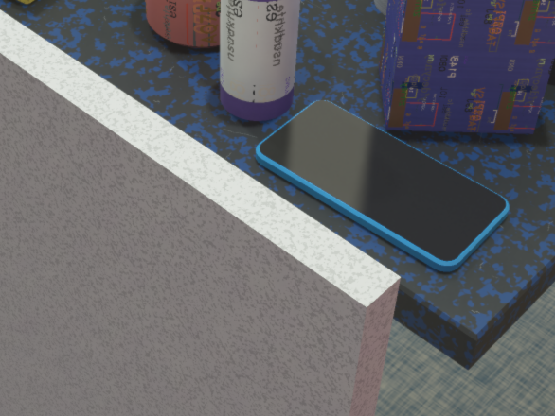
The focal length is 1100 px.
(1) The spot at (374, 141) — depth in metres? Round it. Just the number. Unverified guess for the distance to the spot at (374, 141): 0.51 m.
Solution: 0.67
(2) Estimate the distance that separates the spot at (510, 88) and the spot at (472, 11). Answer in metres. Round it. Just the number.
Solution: 0.06
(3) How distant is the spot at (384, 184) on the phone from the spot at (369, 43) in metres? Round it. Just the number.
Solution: 0.15
